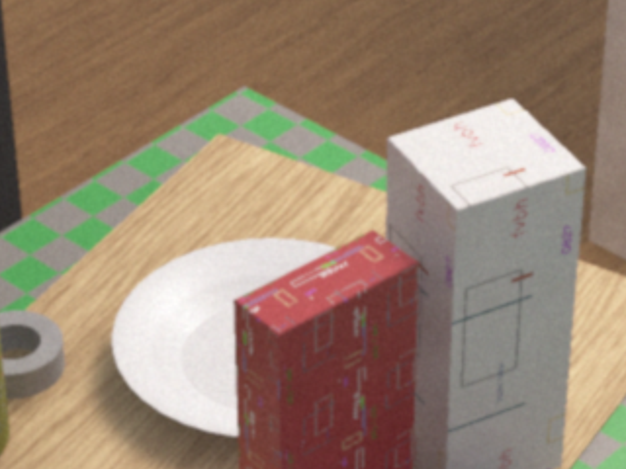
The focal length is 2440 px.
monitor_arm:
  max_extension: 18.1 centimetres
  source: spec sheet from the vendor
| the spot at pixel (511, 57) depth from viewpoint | 308.8 centimetres |
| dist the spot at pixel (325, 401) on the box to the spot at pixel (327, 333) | 4.4 centimetres |
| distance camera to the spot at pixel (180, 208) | 154.2 centimetres |
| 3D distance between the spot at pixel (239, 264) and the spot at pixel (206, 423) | 14.8 centimetres |
